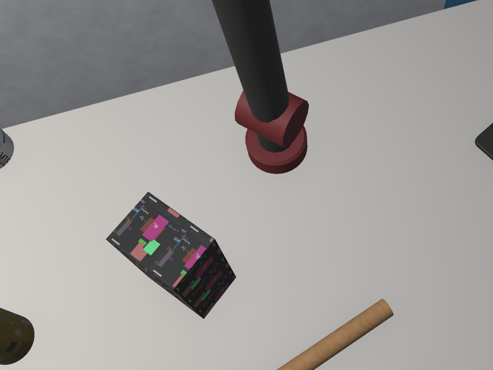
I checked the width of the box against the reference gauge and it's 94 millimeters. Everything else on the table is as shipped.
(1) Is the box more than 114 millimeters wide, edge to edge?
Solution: no
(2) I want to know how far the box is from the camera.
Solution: roughly 793 millimeters
